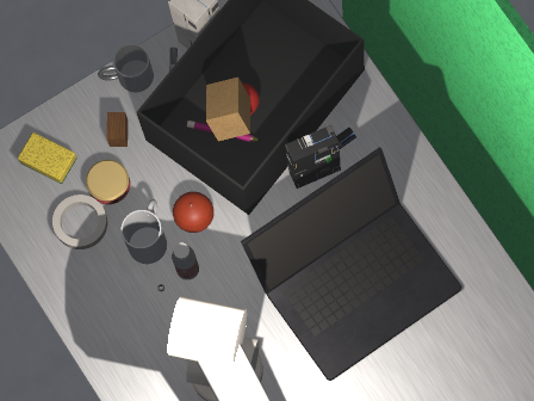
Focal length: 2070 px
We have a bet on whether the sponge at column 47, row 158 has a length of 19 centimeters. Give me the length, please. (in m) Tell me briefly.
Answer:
0.1 meters end to end.
